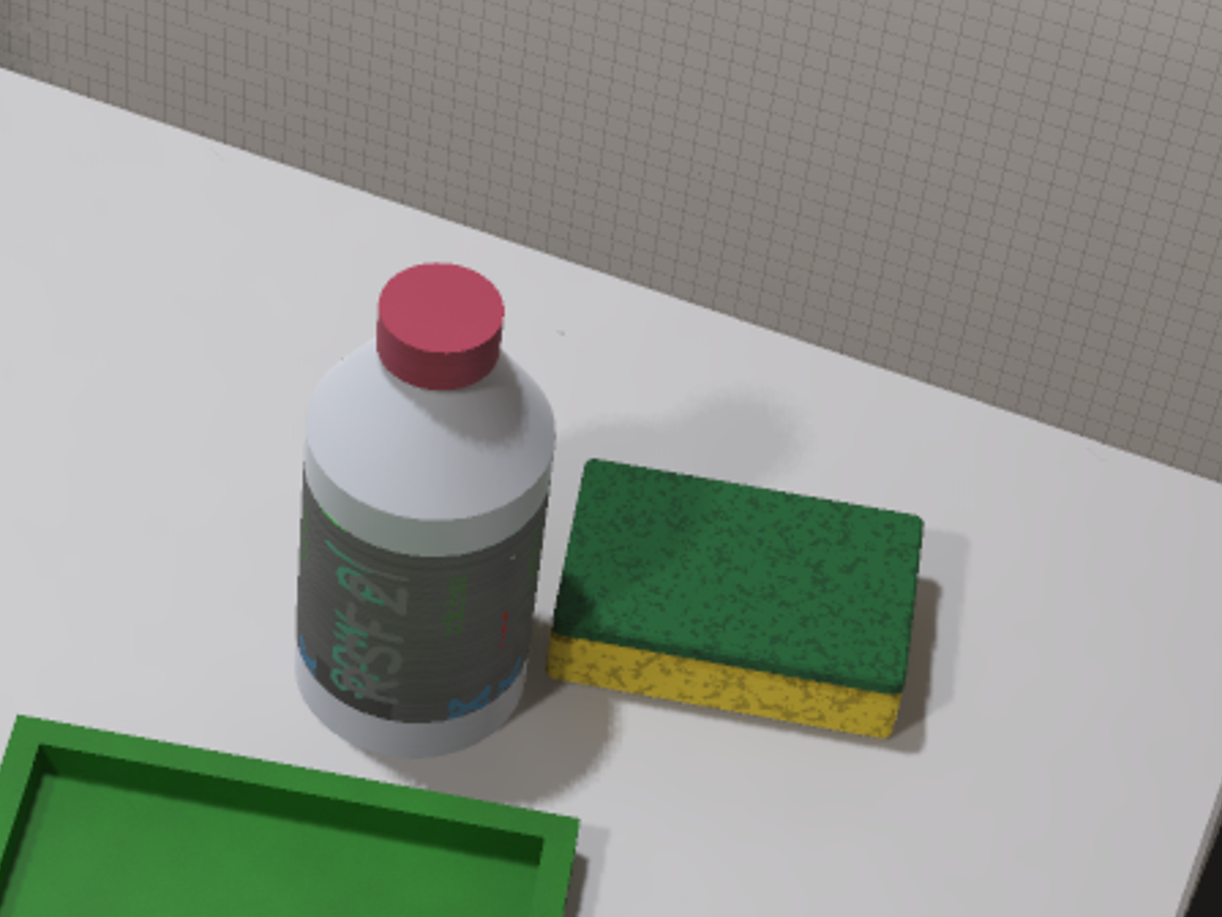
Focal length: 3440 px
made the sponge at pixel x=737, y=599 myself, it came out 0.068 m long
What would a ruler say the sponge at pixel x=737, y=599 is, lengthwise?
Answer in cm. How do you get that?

True span = 6.8 cm, as given
No estimate is needed, so the answer is 6.8 cm.
